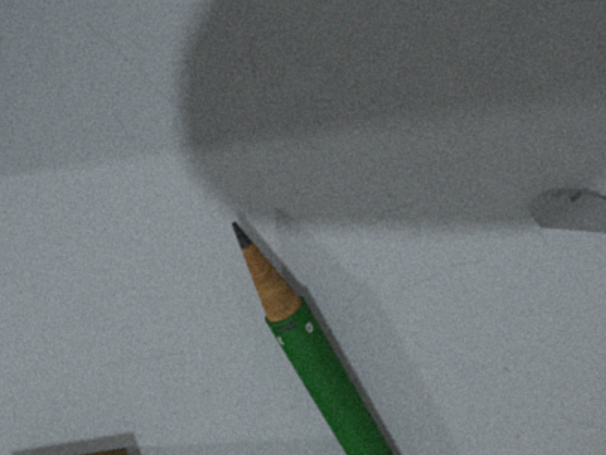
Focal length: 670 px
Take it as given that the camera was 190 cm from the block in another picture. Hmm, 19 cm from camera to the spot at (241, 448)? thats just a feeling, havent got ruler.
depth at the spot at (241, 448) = 18.3 cm
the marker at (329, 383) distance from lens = 16.5 cm
